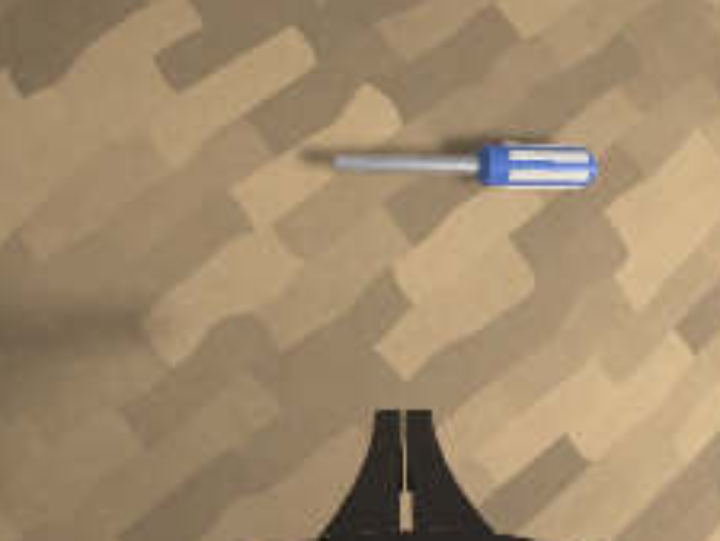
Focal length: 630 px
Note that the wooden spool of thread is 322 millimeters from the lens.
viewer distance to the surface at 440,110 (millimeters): 213
